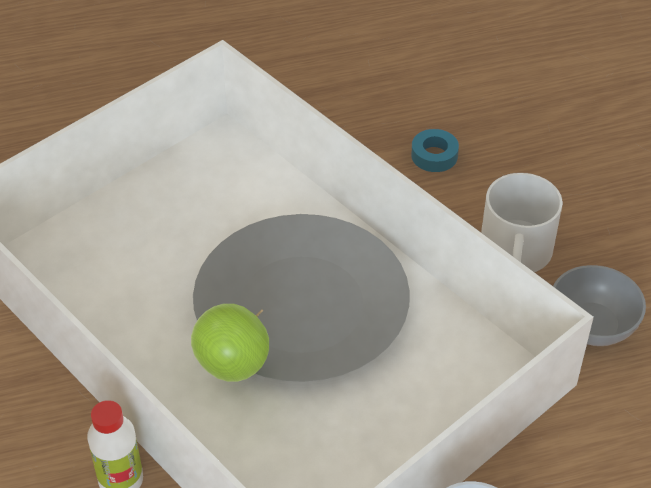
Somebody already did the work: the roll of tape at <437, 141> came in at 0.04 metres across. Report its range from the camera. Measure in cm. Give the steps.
Actual size ≈ 4.0 cm (given)
Endpoints: (411, 148), (458, 152)
Size in the image = √((458 − 411)² + (152 − 148)²) = 47 px
Focal length ≈ 1300 px
Distance from the camera = focal length × actual size ÷ size in the image = 1300 × 4.0 ÷ 47 = 110.6 cm
